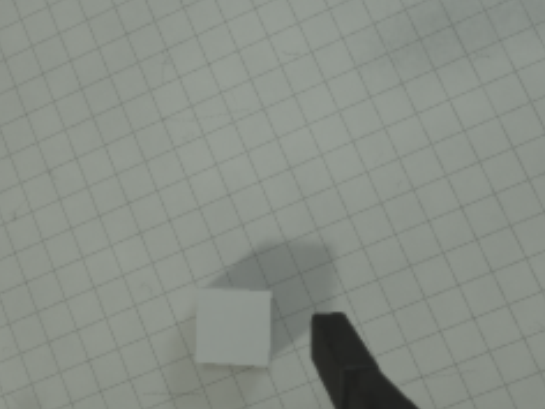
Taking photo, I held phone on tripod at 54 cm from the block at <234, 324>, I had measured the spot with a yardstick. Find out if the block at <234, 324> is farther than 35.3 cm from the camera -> yep
